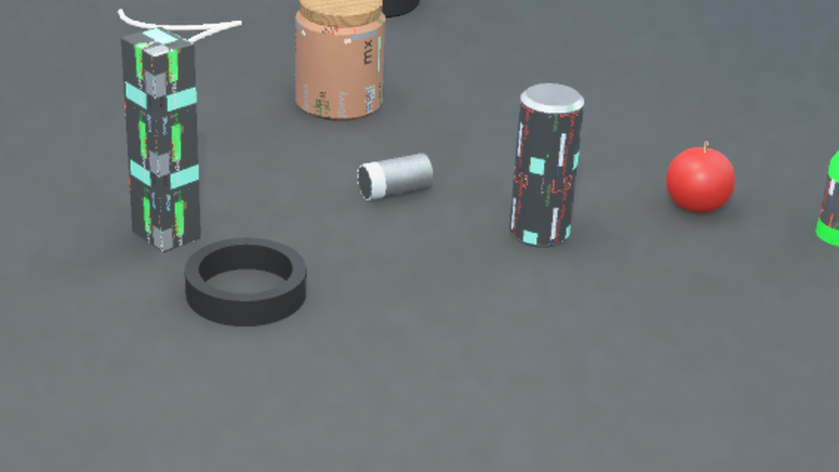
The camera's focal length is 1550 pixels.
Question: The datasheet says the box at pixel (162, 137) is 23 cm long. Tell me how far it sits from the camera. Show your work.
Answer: True size ≈ 23.0 cm (your figure)
Opposite edges: (157, 27), (164, 251)
Size in the image = √((164 - 157)² + (251 - 27)²) = 224 px
Depth = focal length · true size / size in the image = 1550 · 23.0 / 224 = 159.2 cm
